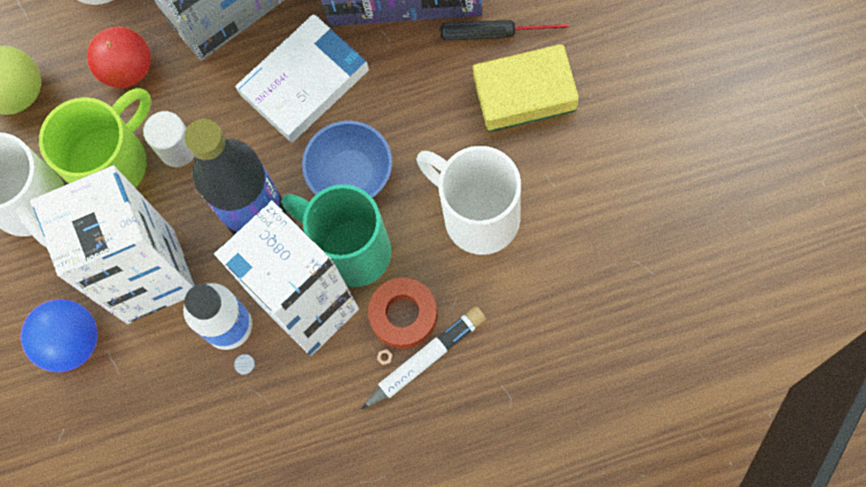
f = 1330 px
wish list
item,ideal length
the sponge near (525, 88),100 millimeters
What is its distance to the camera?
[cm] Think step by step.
Actual span: about 9.5 cm
Opposite edges: (478, 99), (572, 77)
Span in pixels = sqrt((572 - 478)^2 + (99 - 77)^2) = 97 px
Depth = focal length * actual span / span in pixels = 1330 * 9.5 / 97 = 130.3 cm
